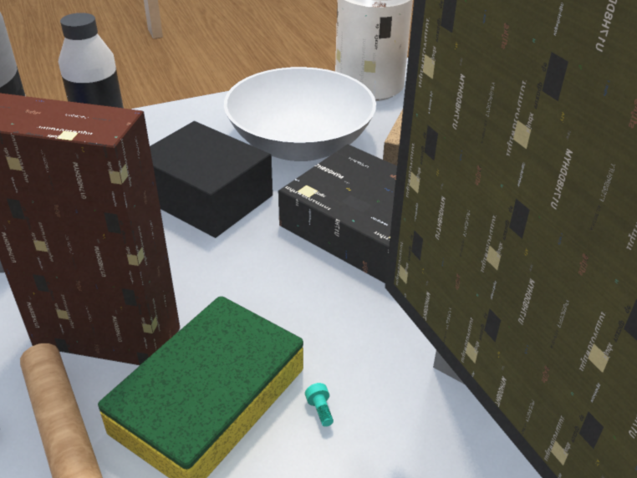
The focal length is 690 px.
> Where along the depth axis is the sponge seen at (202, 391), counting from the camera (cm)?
42.2
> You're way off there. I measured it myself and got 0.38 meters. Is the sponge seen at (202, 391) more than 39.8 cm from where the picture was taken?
no
